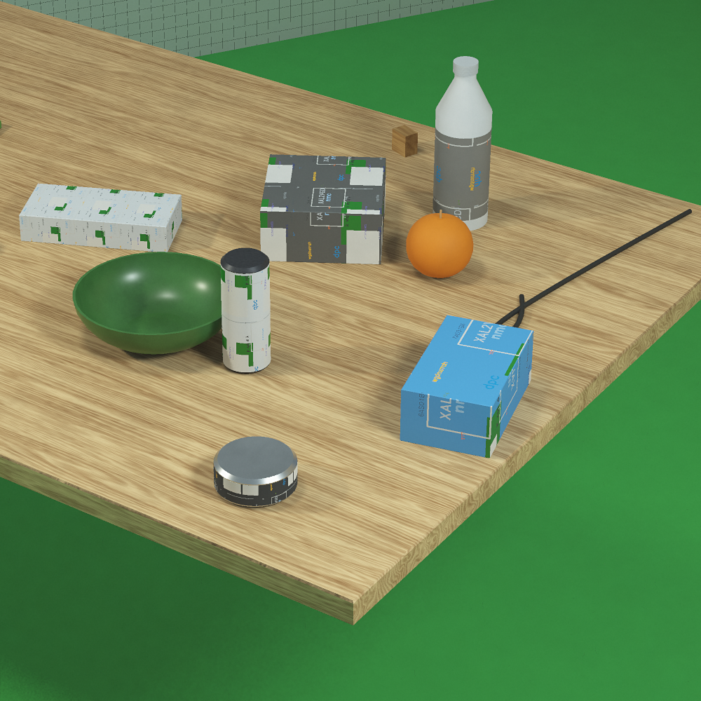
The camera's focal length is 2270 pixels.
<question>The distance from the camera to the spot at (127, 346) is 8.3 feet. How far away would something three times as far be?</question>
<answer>24.9 feet</answer>
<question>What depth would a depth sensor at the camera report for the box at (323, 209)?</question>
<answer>about 9 feet</answer>
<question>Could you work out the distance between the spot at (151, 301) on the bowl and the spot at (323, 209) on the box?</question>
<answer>about 0.8 feet</answer>
